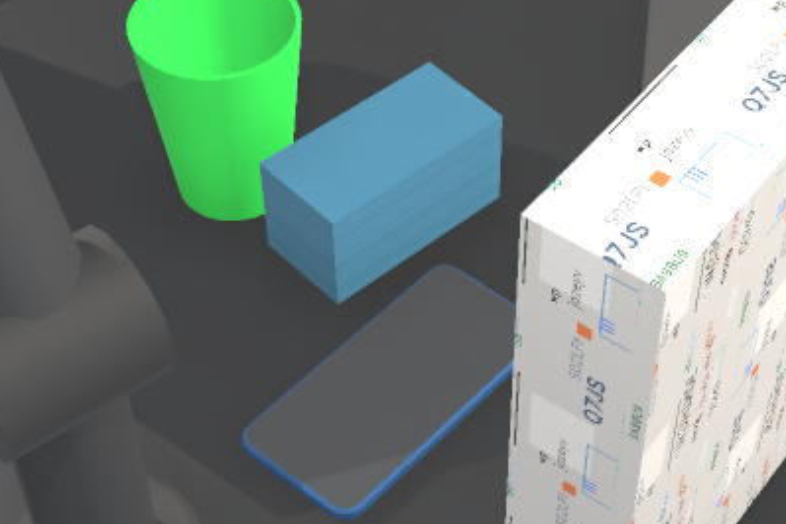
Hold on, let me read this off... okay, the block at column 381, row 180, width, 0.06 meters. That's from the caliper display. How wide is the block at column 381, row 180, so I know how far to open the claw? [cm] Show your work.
Real size = 6.0 cm (your figure)
There's nothing to calculate: the width is 6.0 cm.
